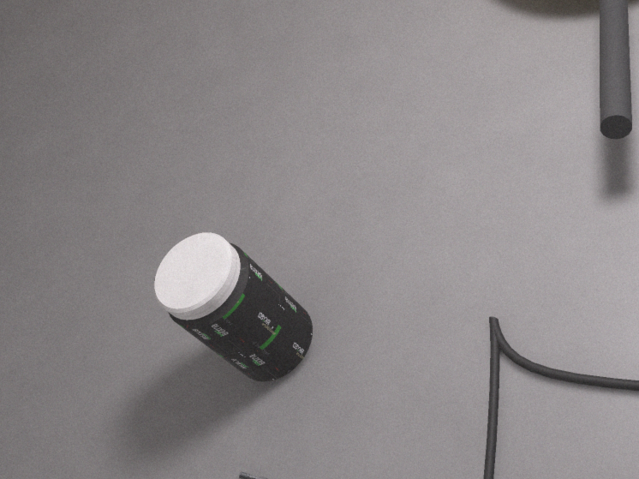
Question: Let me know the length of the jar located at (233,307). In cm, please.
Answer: 13

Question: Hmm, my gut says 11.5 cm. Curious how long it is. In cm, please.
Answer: 13

